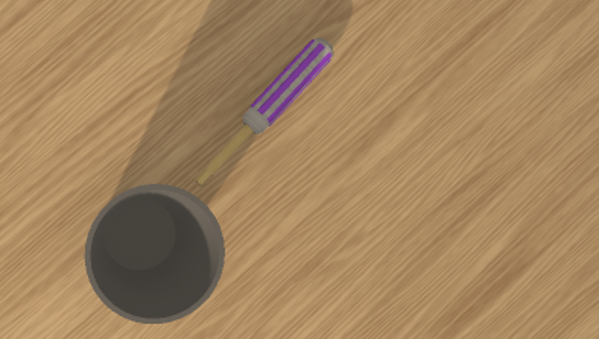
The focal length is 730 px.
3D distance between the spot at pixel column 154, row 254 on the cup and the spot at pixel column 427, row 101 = 8.2 inches
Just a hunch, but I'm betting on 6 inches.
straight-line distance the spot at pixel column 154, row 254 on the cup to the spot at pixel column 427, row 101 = 8.2 inches
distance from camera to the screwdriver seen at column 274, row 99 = 18 inches
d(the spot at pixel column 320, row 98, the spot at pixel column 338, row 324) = 6 inches
